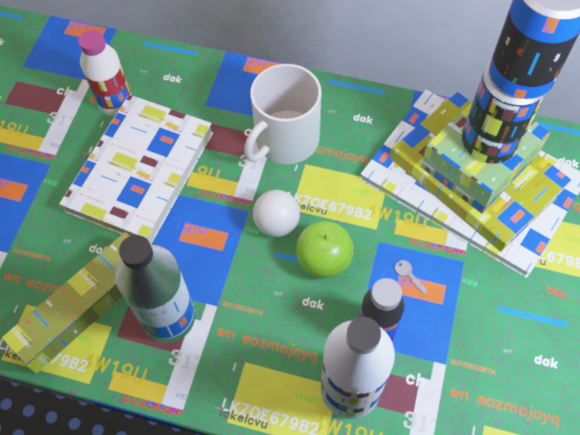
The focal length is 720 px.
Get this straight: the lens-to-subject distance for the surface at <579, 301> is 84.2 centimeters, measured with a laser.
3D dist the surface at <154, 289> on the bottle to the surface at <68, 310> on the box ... 16 centimeters.
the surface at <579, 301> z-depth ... 84.2 centimeters.
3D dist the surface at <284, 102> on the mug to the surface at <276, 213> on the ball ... 18.4 centimeters.
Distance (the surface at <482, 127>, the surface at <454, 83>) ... 62.7 centimeters.
